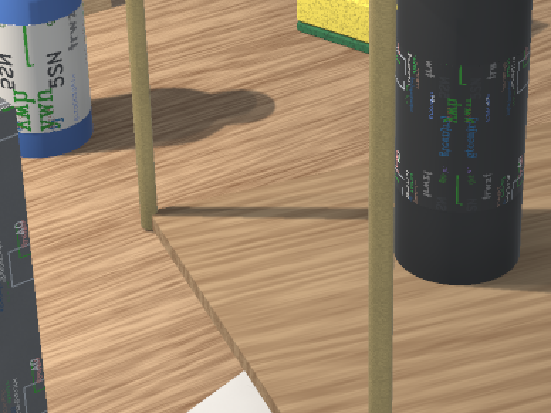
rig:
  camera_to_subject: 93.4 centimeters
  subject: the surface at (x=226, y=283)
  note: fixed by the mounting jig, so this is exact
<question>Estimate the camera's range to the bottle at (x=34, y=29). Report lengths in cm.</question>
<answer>The depth is 101.9 centimeters.</answer>
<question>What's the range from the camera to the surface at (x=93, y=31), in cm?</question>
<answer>118.5 centimeters.</answer>
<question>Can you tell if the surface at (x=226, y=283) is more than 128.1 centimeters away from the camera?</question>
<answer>No</answer>
